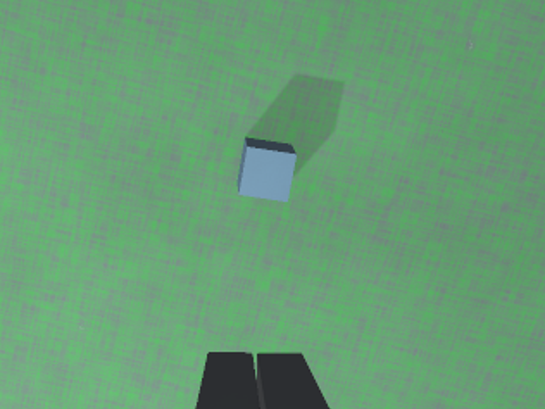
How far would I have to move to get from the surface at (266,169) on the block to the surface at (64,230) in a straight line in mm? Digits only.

98

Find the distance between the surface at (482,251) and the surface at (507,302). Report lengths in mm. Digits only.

29

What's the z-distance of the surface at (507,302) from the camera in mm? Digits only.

358

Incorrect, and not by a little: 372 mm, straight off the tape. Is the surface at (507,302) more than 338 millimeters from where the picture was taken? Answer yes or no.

yes

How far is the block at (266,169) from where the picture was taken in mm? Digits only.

321

